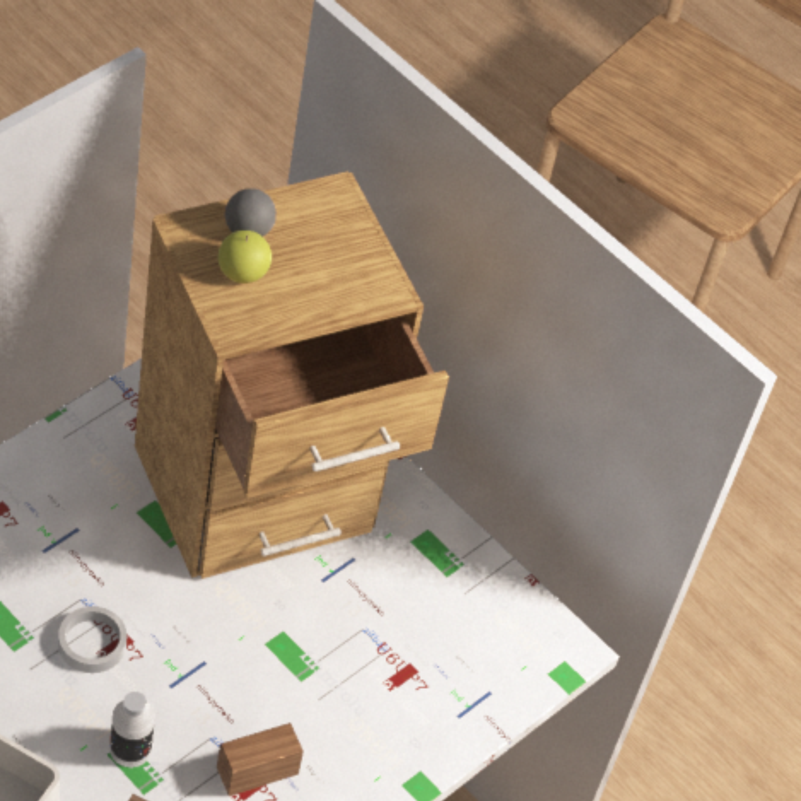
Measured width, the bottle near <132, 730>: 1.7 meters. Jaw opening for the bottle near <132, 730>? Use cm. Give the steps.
1.7 meters can't be right, so I'll go by the picture.
Distance from the camera ≈ 319.6 cm
Endpoints: (111, 727), (152, 730)
Size in the image = √((152 − 111)² + (730 − 727)²) = 41 px
Focal length ≈ 2440 px
Physical size = distance from the camera × size in the image / focal length = 319.6 × 41 / 2440 = 5.4 cm
